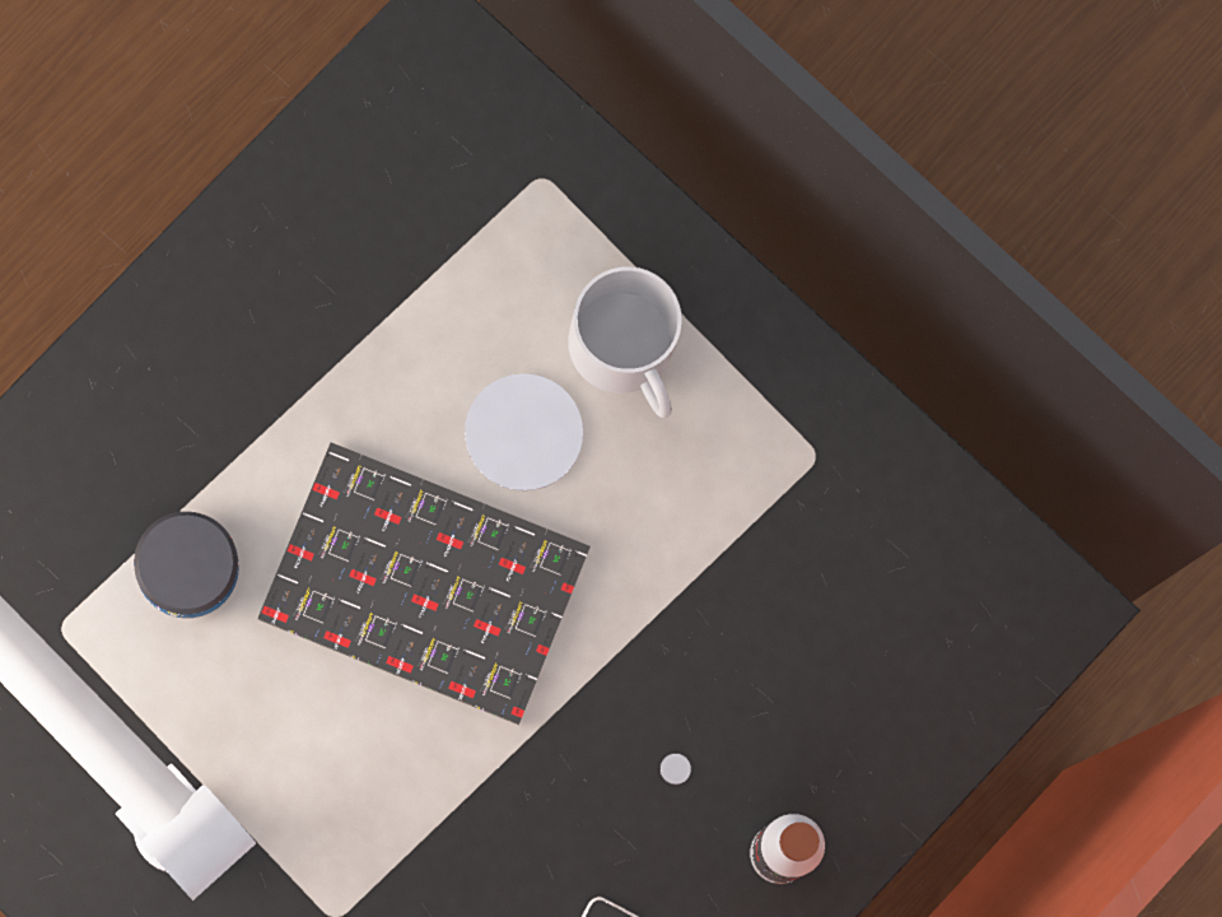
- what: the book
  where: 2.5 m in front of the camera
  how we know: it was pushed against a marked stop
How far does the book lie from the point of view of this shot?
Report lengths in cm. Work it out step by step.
Depth ≈ 250.0 cm, as given
No estimate is needed, so the answer is 250.0 cm.
